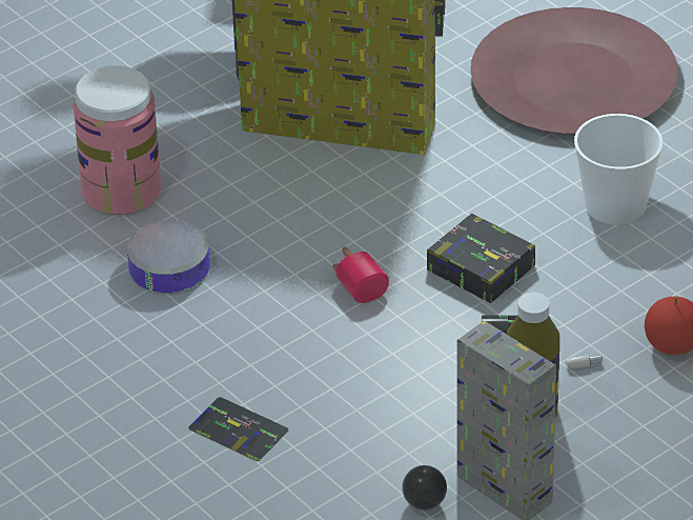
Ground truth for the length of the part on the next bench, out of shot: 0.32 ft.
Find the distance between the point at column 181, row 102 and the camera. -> 11.4 ft
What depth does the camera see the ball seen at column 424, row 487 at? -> 9.7 ft
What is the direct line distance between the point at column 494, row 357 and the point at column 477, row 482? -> 0.6 ft
